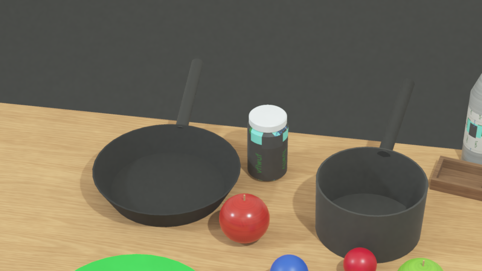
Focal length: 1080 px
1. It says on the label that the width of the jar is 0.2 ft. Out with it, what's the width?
0.2 ft
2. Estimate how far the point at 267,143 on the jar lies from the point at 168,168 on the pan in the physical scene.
about 0.6 ft
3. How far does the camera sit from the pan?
about 5.5 ft
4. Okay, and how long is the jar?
about 0.4 ft
